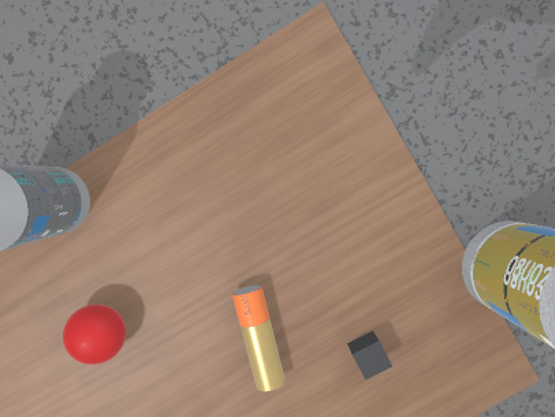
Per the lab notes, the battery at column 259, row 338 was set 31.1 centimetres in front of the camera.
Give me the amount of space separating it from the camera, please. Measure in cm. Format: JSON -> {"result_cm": 31.1}
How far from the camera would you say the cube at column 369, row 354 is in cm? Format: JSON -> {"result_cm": 31.3}
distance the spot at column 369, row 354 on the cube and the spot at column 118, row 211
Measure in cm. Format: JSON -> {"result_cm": 19.8}
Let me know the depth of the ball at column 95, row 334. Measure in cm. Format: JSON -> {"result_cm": 29.3}
